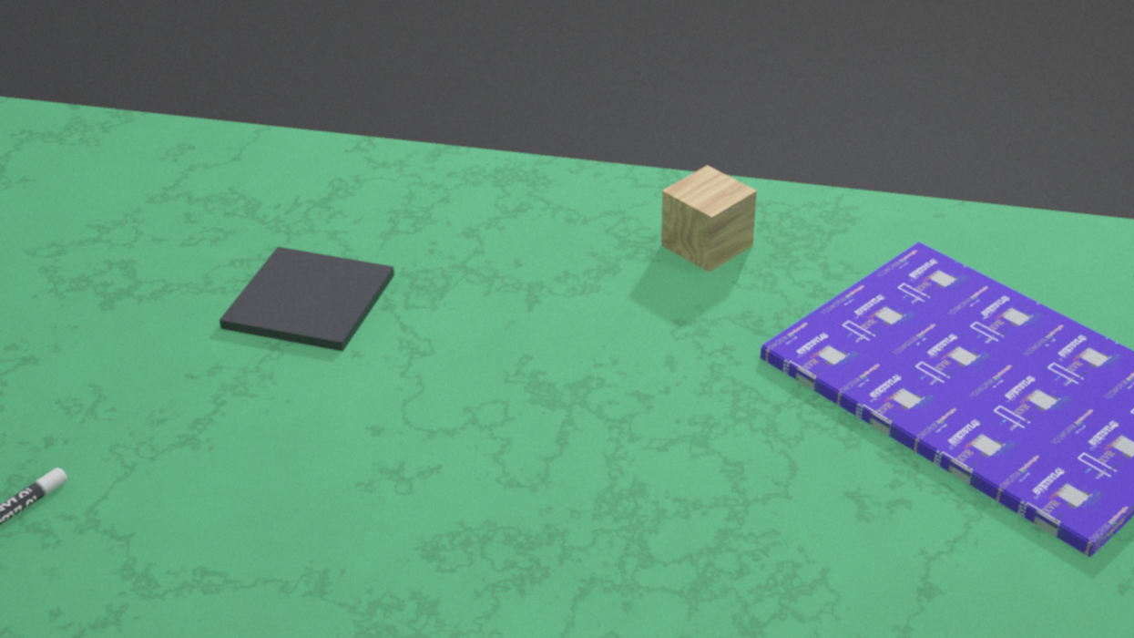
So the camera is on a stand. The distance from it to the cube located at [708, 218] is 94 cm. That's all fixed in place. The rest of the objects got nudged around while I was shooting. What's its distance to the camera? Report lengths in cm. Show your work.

Depth = 94.0 cm (your figure)
Answer: 94.0 cm
